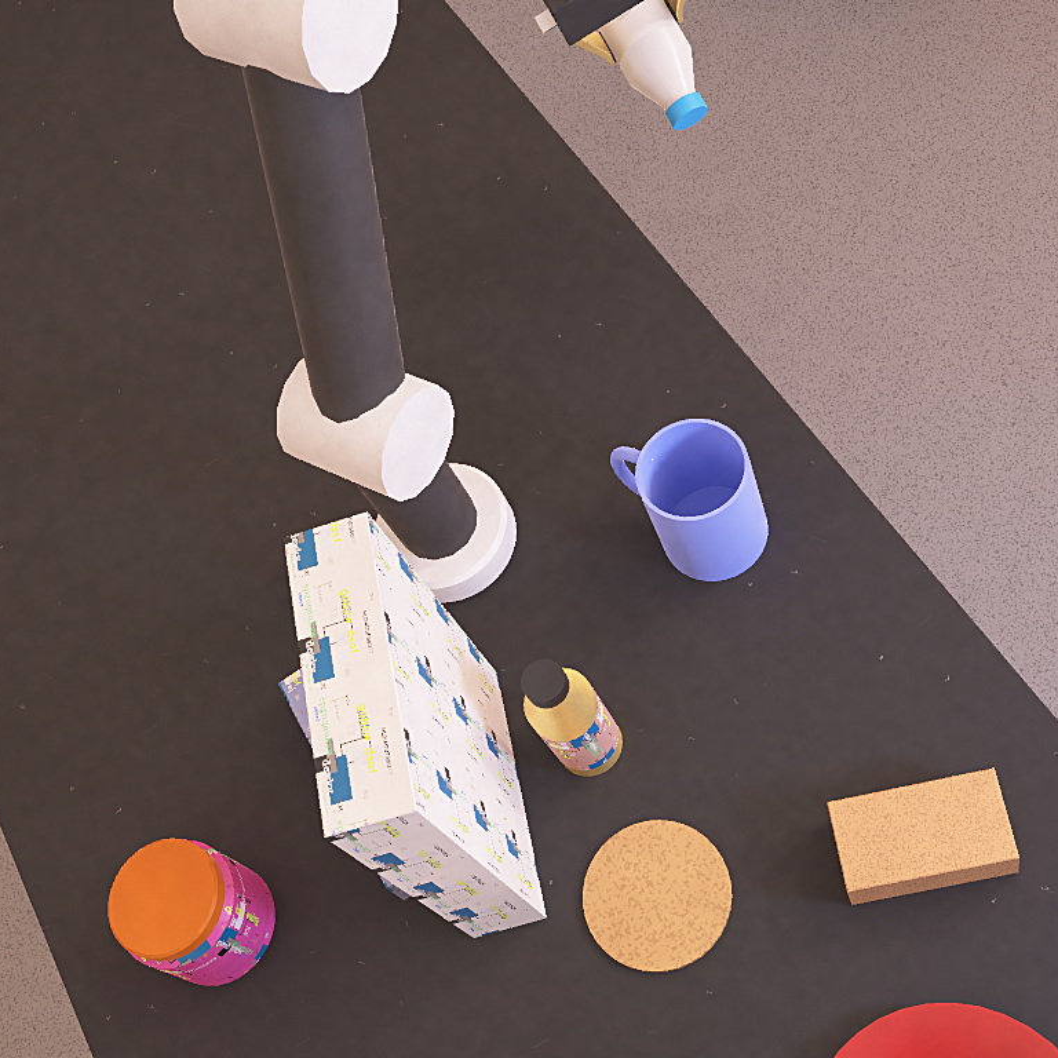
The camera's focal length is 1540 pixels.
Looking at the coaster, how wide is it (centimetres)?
10.3 cm
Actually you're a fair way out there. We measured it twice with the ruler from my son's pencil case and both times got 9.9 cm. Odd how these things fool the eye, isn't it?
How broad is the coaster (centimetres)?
9.9 cm
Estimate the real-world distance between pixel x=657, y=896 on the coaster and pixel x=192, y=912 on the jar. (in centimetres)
30.5 cm
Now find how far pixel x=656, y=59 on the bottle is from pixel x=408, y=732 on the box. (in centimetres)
56.1 cm
